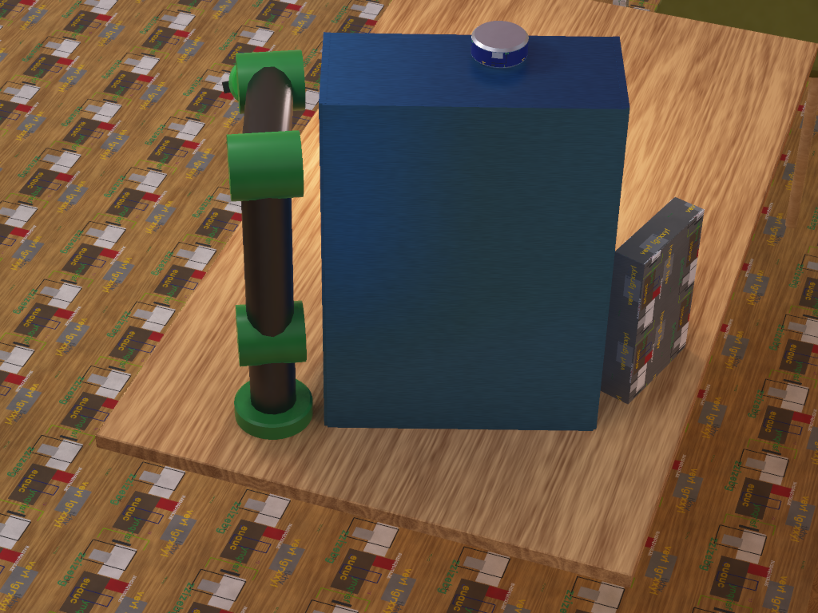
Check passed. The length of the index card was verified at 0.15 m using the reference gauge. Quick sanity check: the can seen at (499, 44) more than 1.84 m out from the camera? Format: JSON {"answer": true}
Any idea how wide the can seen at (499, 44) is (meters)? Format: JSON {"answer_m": 0.08}
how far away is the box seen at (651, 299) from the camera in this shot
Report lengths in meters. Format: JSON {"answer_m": 3.21}
